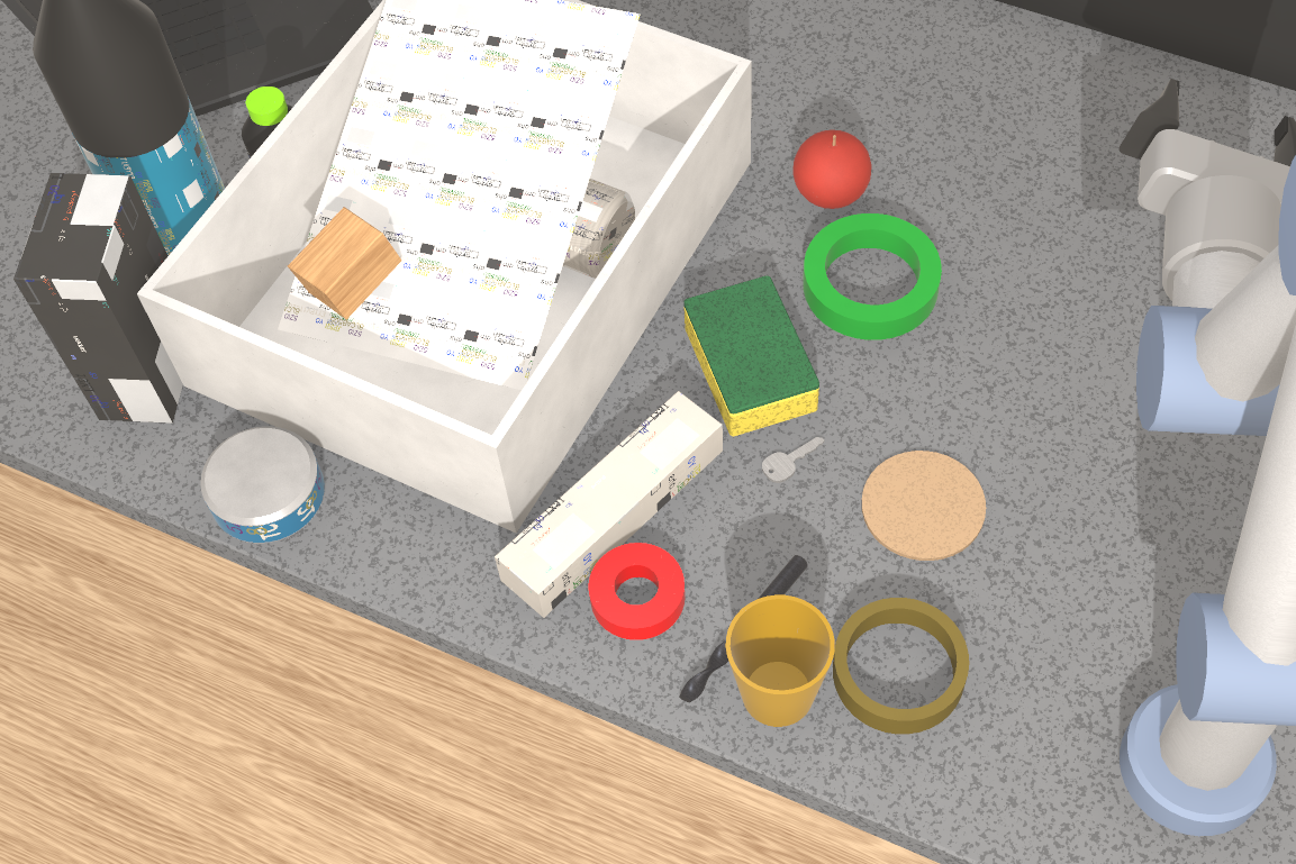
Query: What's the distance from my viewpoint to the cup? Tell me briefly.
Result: Approximately 1.166 m.
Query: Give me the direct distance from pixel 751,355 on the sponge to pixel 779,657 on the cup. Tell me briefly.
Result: Roughly 0.24 m.
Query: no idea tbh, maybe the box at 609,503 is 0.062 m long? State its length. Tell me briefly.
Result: Approximately 0.194 m.
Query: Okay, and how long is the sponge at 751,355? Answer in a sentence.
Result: It's 0.117 m long.
